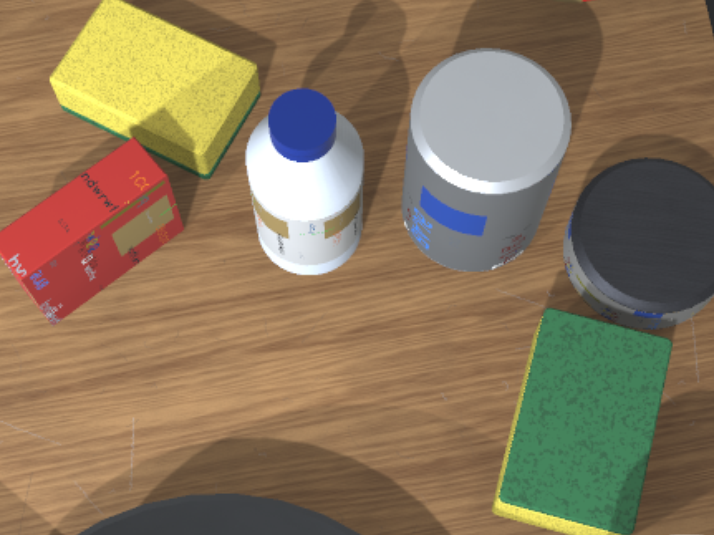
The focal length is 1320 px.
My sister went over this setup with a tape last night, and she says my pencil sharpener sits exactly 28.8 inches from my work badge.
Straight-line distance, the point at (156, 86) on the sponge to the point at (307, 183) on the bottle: 5.3 inches.
